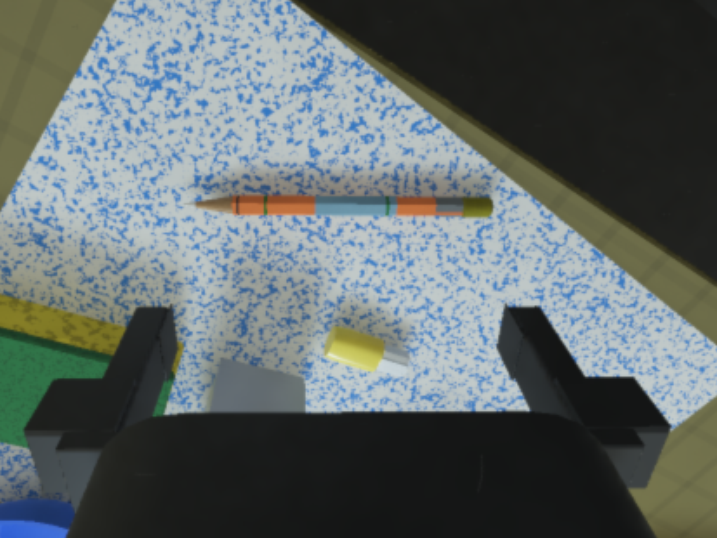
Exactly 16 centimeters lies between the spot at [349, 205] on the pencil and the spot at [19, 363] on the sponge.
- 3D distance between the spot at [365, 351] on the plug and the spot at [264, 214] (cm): 8
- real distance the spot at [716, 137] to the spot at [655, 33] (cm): 24
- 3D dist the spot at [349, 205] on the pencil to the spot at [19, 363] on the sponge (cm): 16
